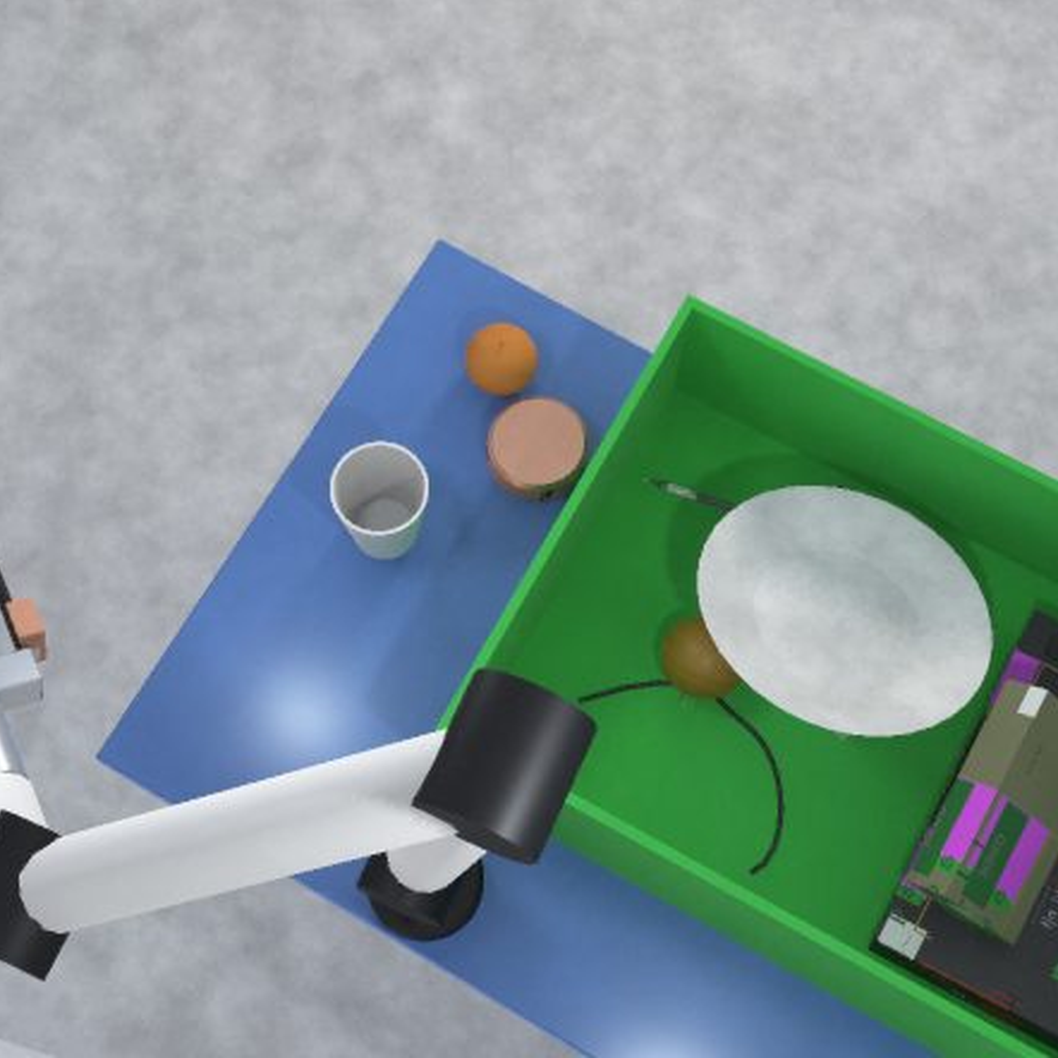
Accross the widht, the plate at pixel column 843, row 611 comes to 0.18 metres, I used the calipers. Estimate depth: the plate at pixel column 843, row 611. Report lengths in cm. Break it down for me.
Physical span = 18.0 cm (given)
Edges: (706, 541), (982, 679)
Span in pixels = √((982 − 706)² + (679 − 541)²) = 309 px
Focal length ≈ 2030 px
Depth = focal length × physical span / span in pixels = 2030 × 18.0 / 309 = 118.3 cm
